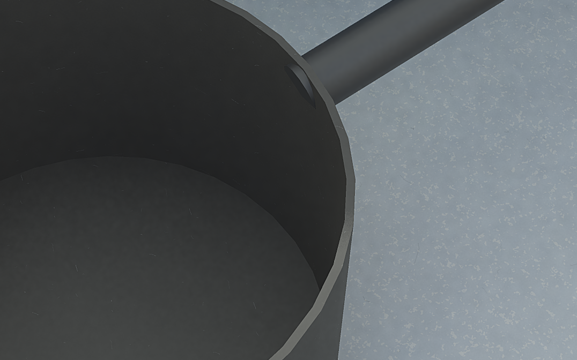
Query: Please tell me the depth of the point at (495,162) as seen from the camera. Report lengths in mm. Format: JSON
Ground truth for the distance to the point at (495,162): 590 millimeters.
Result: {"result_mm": 590}
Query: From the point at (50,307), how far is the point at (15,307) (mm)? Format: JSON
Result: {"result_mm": 14}
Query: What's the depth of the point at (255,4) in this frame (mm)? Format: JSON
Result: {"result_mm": 645}
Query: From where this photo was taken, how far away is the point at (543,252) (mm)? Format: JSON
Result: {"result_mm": 563}
